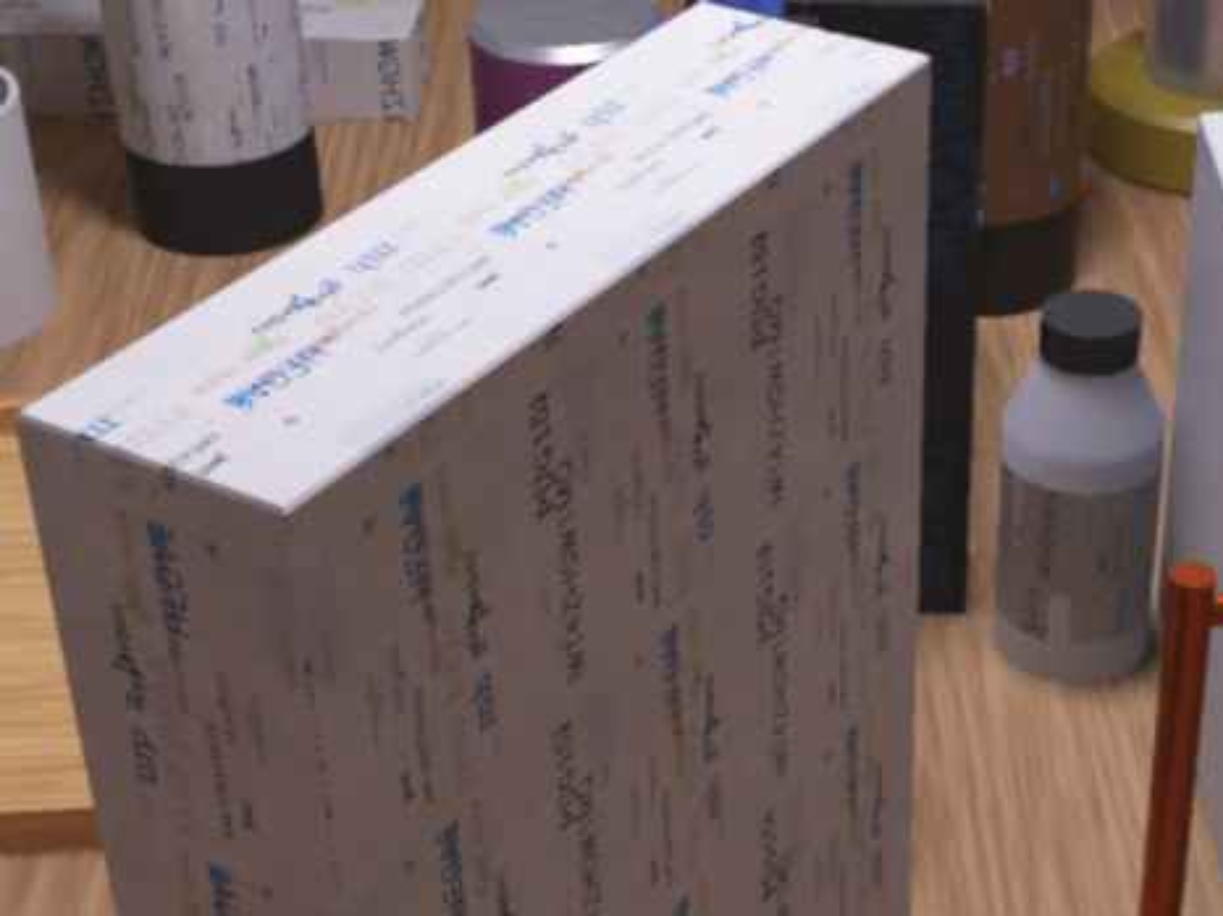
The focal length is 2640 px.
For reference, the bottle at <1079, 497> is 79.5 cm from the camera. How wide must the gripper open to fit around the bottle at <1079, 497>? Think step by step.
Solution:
Distance from the camera = 79.5 cm, as given
Edge pixels: (1000, 482), (1159, 489)
Size in pixels = sqrt((1159 - 1000)^2 + (489 - 482)^2) = 159 px
True size = distance from the camera * size in pixels / focal length = 79.5 * 159 / 2640 = 4.8 cm
